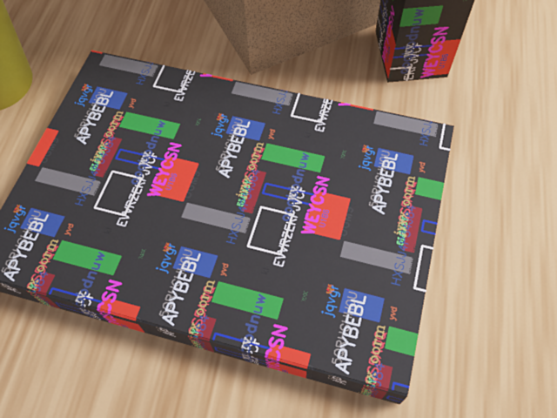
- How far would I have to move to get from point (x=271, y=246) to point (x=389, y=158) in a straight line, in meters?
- 0.082 metres
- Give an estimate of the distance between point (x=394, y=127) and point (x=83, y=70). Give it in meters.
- 0.189 metres
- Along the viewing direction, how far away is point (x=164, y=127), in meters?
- 0.328 metres
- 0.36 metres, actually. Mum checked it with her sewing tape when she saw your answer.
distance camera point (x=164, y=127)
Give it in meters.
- 0.36 metres
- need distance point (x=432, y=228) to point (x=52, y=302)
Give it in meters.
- 0.216 metres
